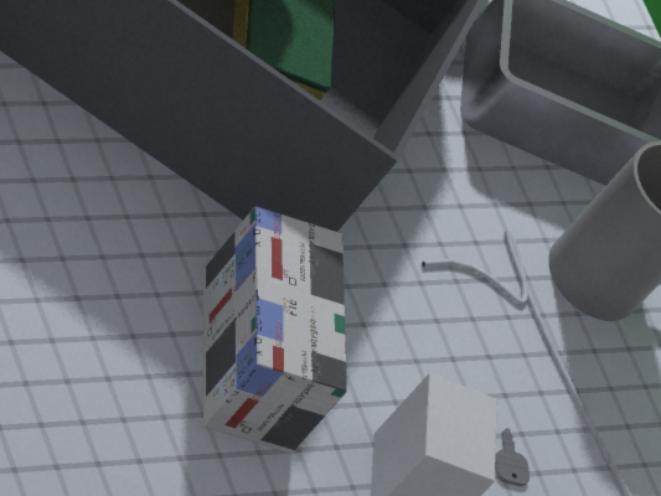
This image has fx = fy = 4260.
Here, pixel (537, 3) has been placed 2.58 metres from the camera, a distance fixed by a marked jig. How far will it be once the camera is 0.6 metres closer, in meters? 1.98 metres
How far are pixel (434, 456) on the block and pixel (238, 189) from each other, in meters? 0.21 metres
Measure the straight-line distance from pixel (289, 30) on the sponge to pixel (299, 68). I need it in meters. 0.03 metres
